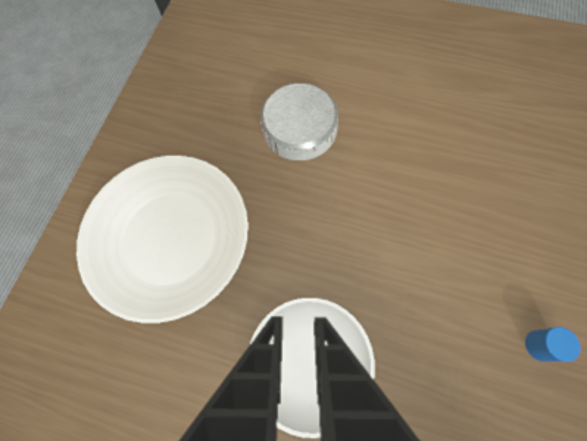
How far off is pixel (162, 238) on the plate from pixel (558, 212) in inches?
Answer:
16.1
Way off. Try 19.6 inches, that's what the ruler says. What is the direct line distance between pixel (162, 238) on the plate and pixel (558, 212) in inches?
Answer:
19.6
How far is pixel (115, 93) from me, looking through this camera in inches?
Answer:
72.5
